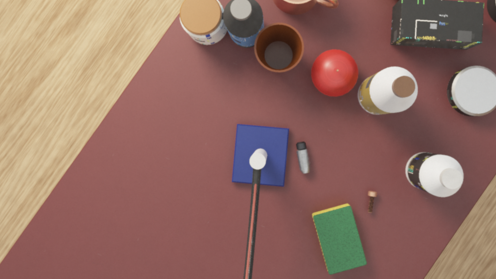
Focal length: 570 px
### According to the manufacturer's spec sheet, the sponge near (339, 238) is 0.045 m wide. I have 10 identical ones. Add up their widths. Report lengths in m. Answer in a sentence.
Going by the figure you gave, it's 0.45 m.

